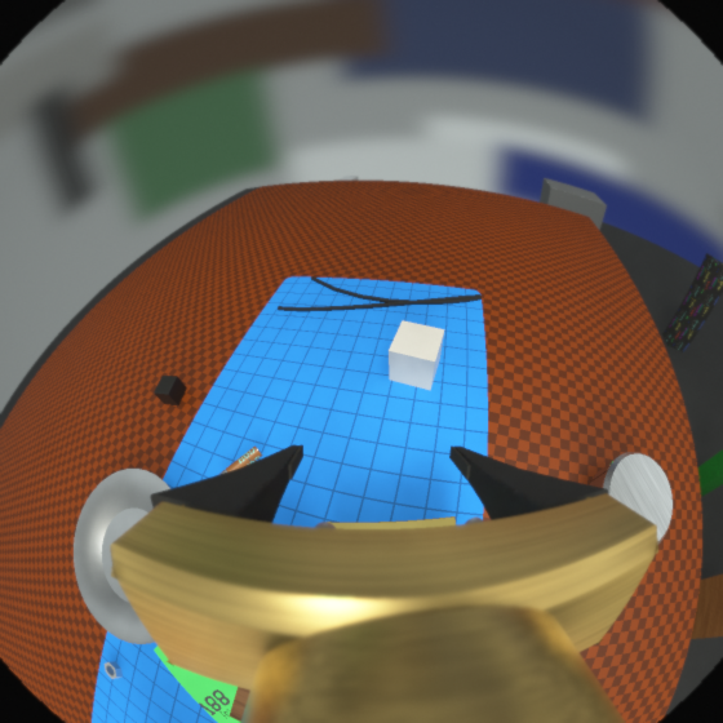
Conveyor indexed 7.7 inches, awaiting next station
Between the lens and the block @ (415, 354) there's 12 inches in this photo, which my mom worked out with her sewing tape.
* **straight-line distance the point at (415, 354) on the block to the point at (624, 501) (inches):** 10.7
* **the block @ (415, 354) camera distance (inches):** 12
